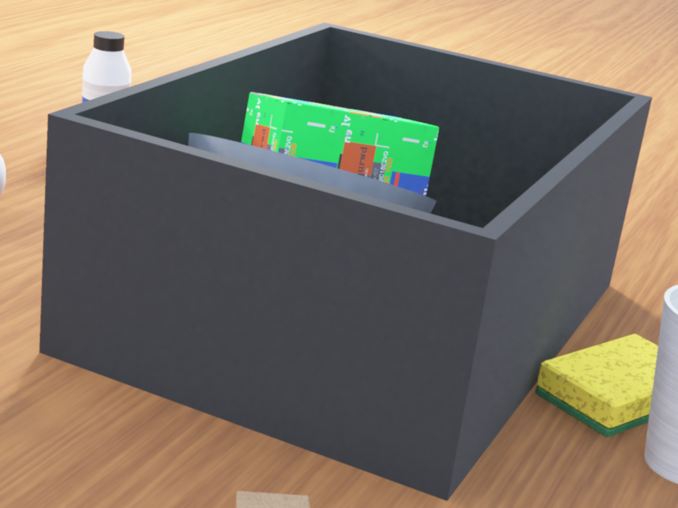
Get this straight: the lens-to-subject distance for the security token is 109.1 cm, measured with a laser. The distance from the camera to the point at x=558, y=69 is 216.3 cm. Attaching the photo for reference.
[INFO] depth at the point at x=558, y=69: 216.3 cm
